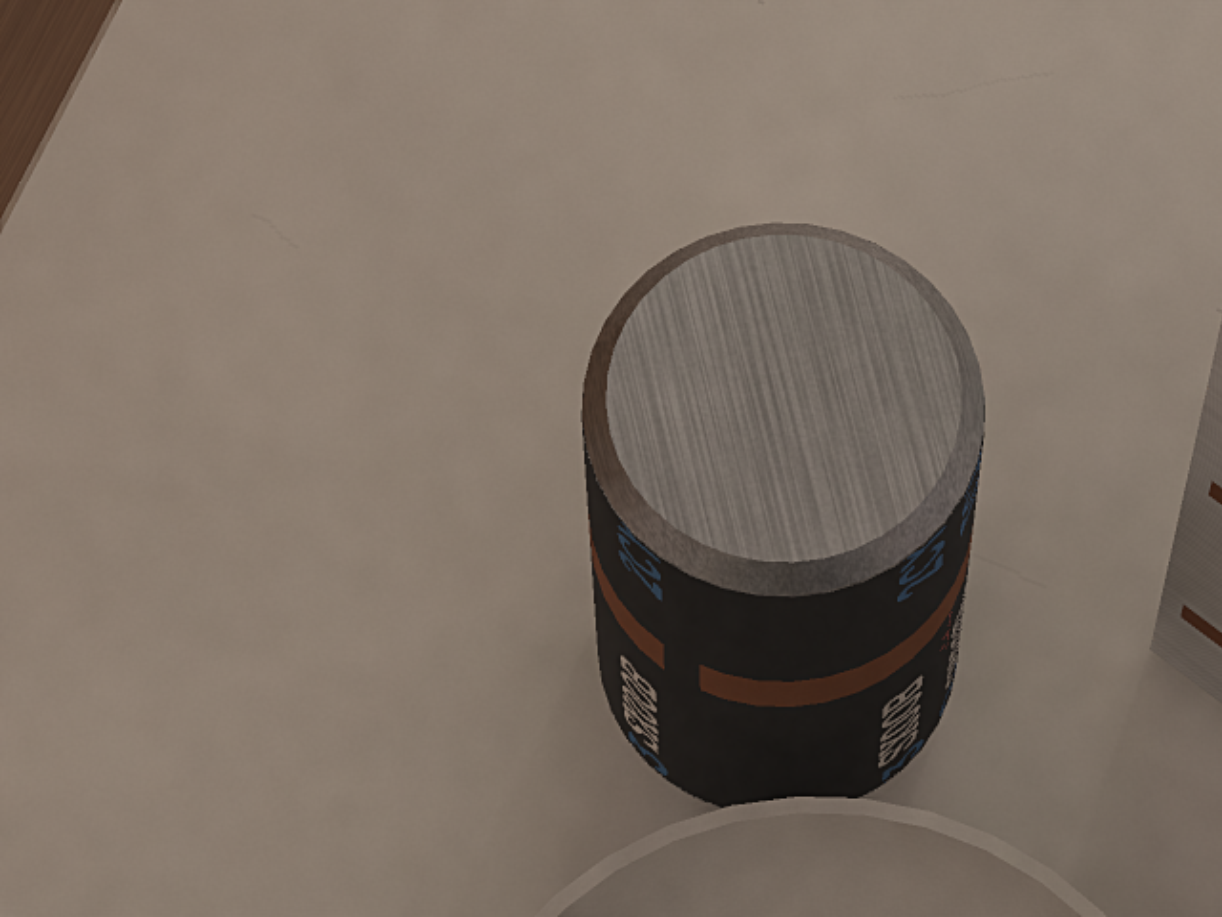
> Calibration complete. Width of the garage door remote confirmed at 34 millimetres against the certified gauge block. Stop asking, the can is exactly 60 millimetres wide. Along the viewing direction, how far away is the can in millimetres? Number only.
758
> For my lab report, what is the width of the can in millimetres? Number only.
60
